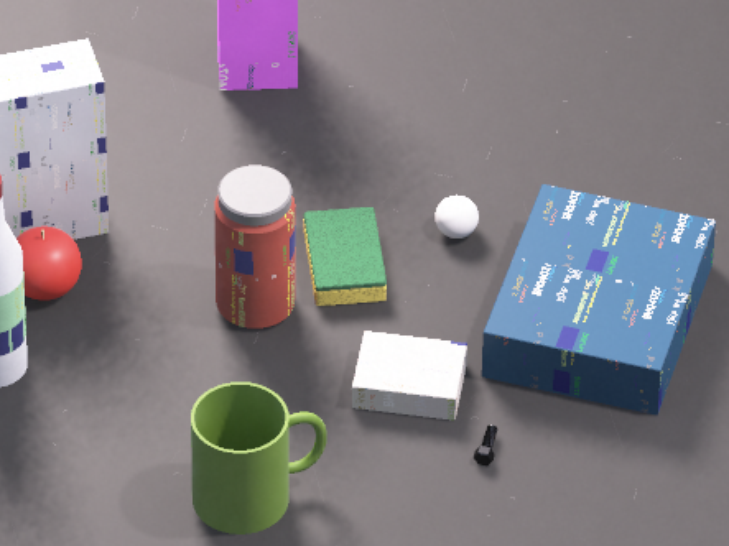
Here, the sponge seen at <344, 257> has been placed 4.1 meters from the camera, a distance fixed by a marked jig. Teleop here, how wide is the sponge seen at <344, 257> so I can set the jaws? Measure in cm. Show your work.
Depth = 410.0 cm, as given
Endpoints: (310, 261), (381, 251)
Span in the image = sqrt((381 - 310)**2 + (261 - 251)**2) = 72 px
Focal length ~ 5800 px
Physical span = depth * span in the image / focal length = 410.0 * 72 / 5800 = 5.1 cm
